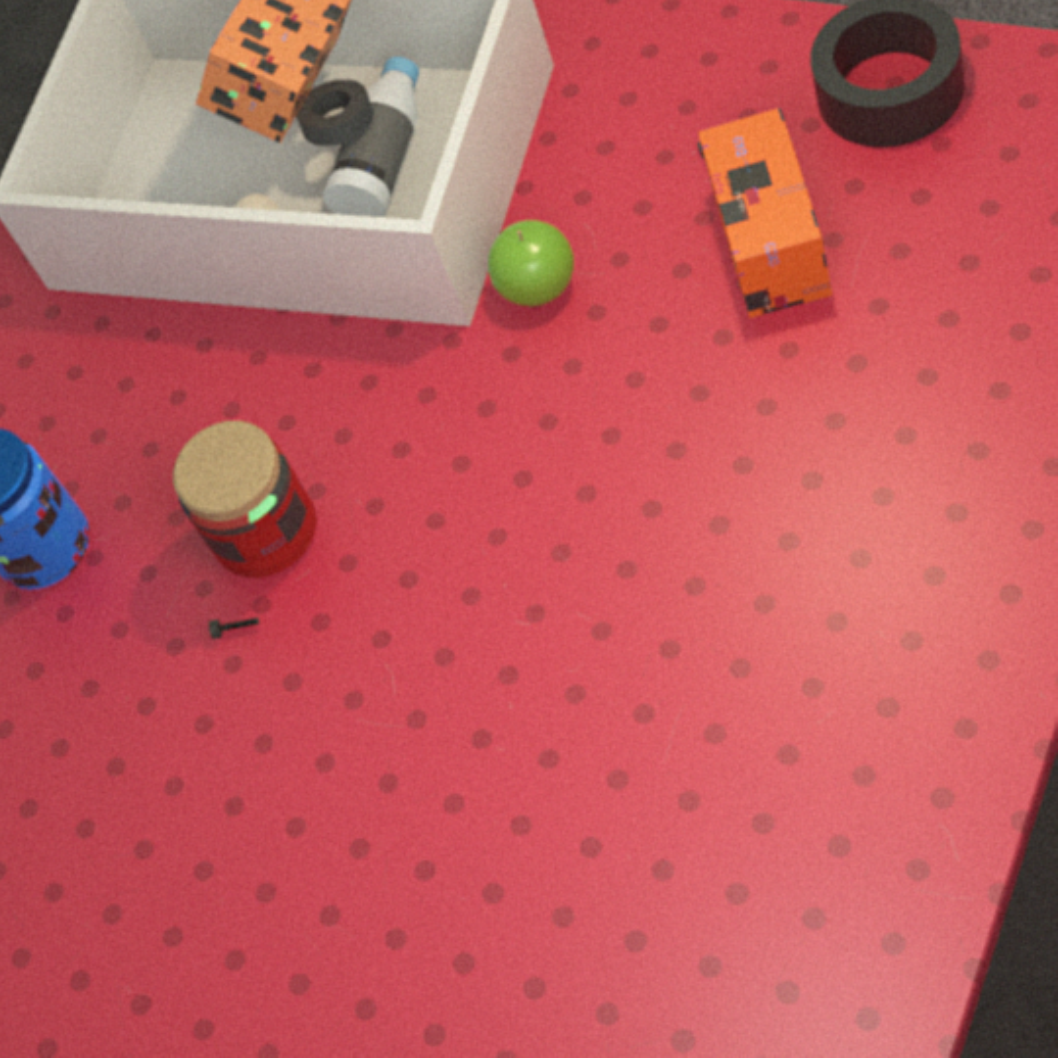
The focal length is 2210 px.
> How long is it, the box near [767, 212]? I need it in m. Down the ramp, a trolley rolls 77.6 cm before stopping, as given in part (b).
About 0.14 metres.
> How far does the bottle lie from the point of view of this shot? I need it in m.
About 1.76 metres.
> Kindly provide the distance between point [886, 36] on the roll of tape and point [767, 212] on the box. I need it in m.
About 0.22 metres.
